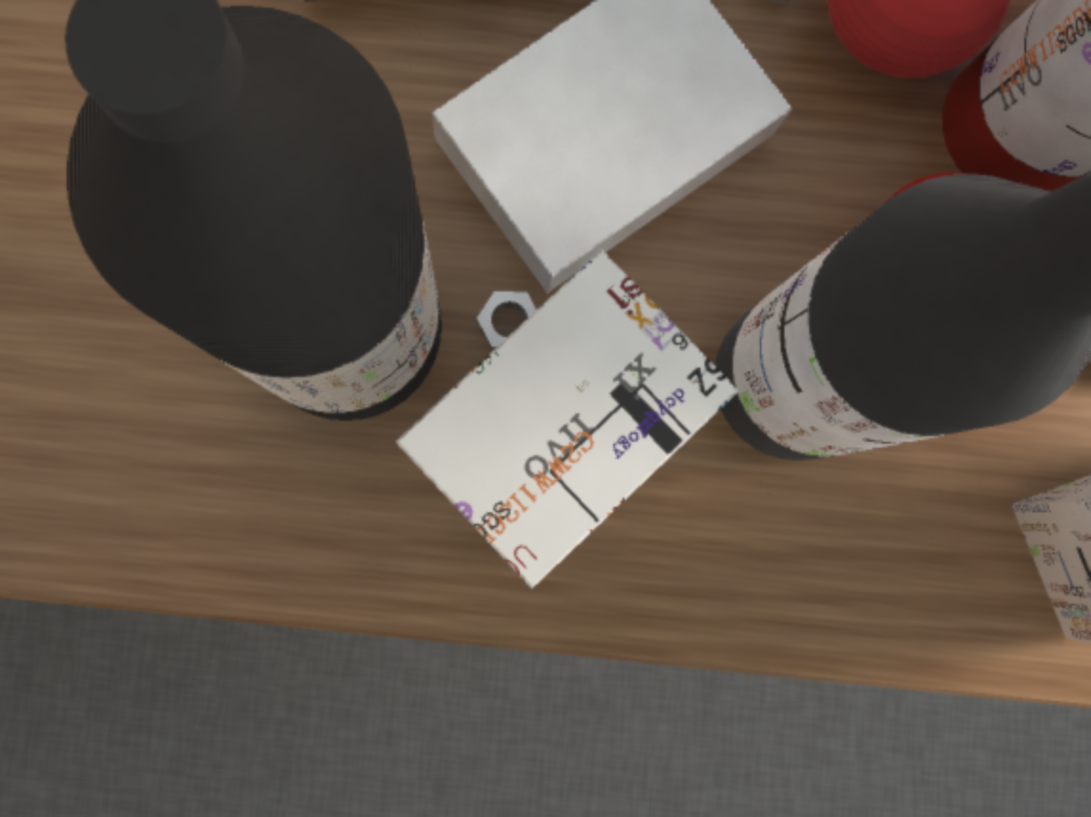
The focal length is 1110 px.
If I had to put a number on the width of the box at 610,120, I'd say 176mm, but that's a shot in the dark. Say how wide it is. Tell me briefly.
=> About 94mm across.
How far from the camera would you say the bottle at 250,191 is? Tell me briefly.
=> 242mm from the camera.
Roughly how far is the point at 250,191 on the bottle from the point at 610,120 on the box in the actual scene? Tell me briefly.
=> Somewhere around 281mm.
